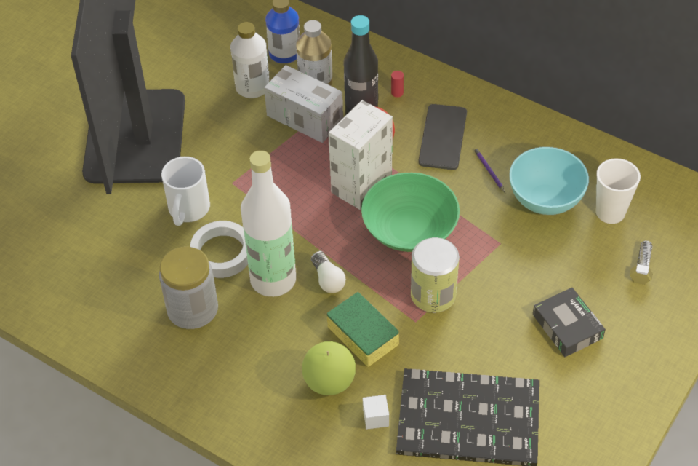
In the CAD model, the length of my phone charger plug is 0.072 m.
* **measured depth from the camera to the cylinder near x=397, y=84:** 2.4 m
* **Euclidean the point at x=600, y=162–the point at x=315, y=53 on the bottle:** 0.5 m
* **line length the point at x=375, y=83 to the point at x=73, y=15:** 0.7 m
